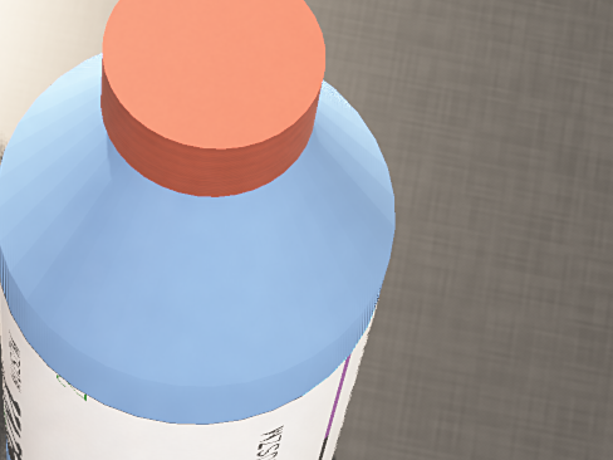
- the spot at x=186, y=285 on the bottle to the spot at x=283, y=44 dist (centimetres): 4
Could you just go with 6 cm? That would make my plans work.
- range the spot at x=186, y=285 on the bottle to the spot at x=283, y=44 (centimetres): 4
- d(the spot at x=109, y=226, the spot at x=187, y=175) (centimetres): 2
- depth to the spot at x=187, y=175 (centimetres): 30
